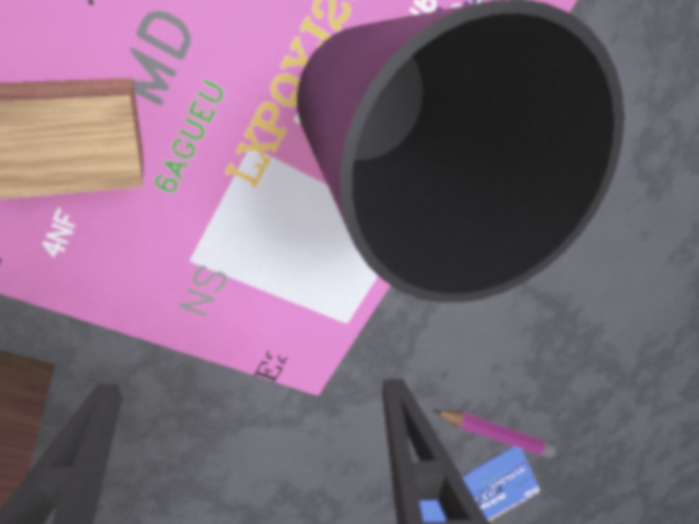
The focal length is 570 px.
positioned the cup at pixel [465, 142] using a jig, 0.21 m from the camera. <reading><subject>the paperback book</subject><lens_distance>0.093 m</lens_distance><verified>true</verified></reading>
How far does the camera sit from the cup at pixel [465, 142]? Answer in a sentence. Relative to the camera, the cup at pixel [465, 142] sits at a depth of 0.21 m.
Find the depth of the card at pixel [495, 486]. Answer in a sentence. The distance between the lens and the card at pixel [495, 486] is 0.369 m.
